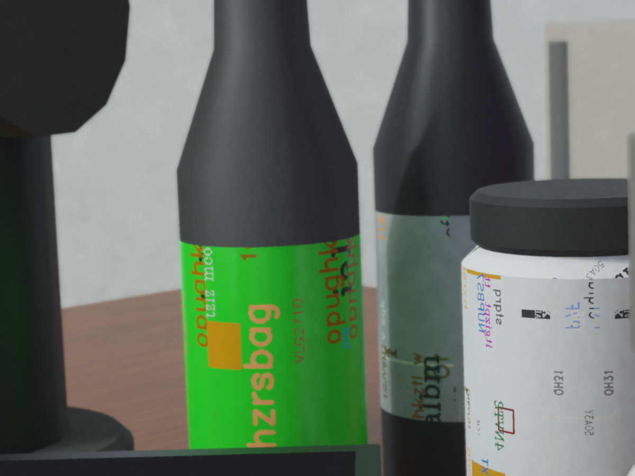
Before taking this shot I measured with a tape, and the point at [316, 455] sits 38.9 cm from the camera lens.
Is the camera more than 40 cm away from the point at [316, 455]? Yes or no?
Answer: No
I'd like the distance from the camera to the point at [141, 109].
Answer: About 262 cm
